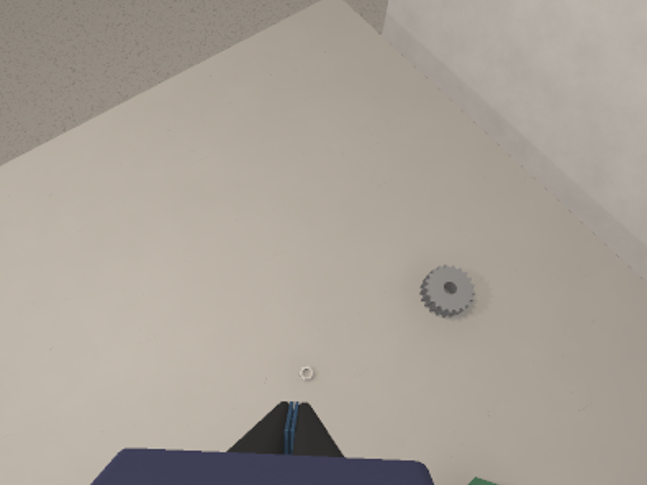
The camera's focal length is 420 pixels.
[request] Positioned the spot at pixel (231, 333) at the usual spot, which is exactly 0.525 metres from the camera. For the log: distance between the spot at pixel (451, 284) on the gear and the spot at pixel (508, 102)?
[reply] 0.451 metres
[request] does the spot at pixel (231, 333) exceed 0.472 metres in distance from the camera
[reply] Yes
